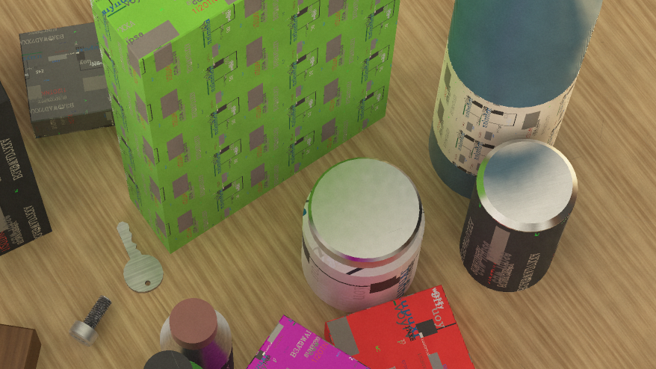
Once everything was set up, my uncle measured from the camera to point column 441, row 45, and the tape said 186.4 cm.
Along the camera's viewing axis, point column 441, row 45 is 186.4 cm out.
